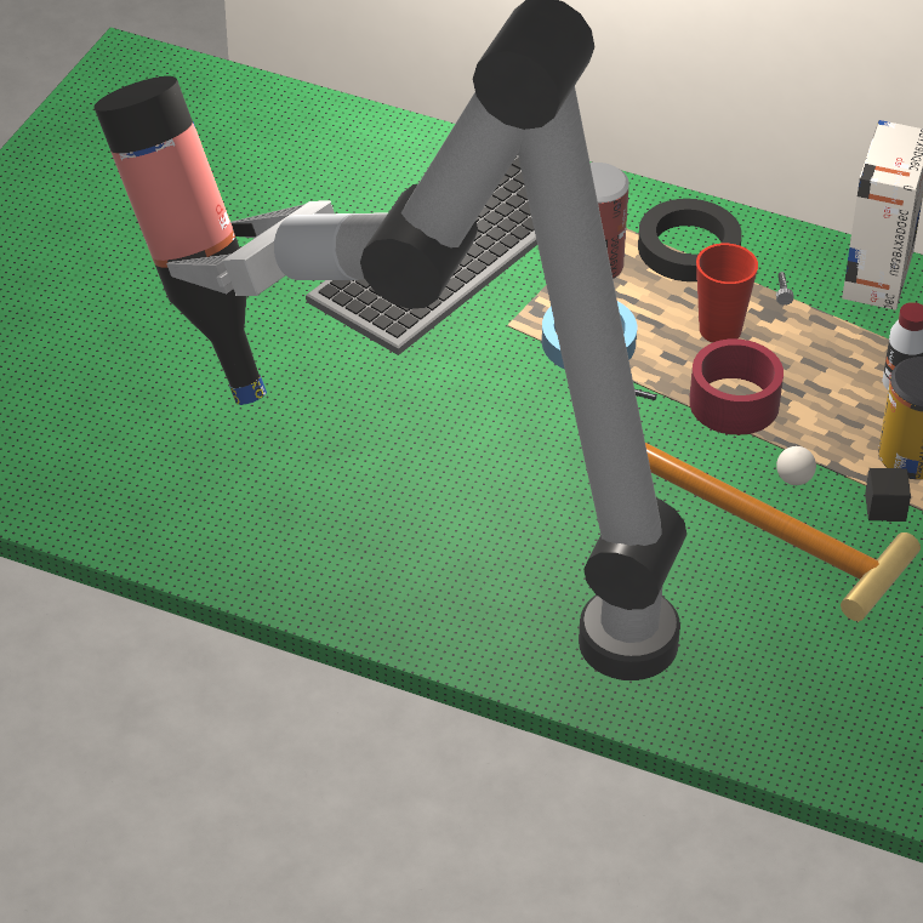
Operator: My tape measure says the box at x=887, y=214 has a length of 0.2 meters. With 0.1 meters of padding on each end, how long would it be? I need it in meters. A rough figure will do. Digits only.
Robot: 0.4
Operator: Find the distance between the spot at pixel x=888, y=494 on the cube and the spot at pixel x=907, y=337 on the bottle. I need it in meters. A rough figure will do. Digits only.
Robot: 0.2
